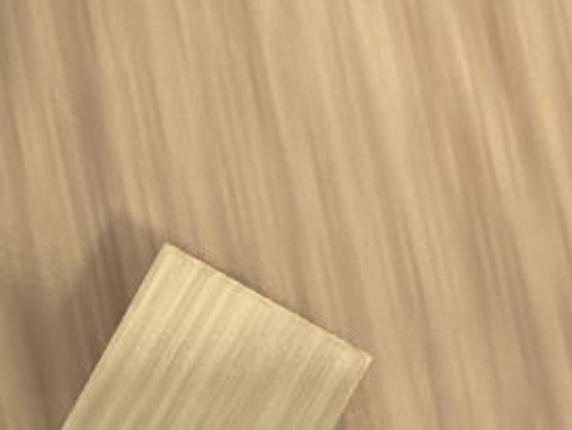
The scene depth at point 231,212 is 0.197 m.
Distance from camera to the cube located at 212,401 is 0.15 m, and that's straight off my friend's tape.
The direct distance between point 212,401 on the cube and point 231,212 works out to 0.044 m.
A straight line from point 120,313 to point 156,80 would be 0.041 m long.
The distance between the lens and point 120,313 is 0.183 m.
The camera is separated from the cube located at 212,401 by 0.15 m.
